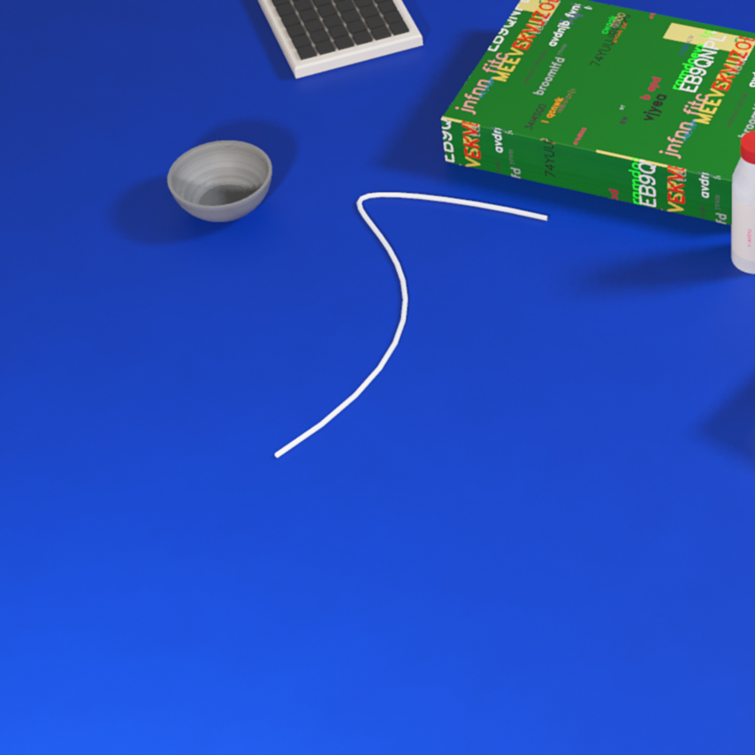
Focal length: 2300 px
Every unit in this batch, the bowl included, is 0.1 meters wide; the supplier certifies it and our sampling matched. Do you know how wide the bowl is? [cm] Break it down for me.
Actual size = 10.0 cm (from the question)
There's nothing to calculate: the width is 10.0 cm.
